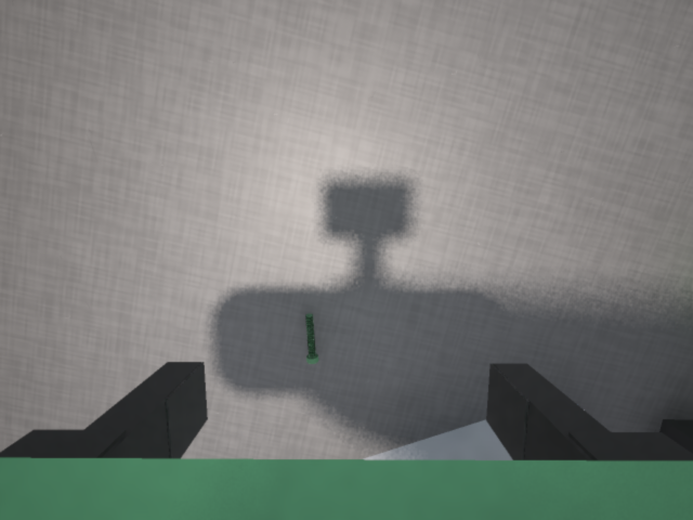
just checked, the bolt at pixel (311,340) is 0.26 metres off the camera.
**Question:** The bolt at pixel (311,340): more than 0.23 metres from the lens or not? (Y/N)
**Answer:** Y

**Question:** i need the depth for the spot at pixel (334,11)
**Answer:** 0.22 metres from the camera.

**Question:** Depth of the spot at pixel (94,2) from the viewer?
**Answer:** The depth is 0.22 metres.

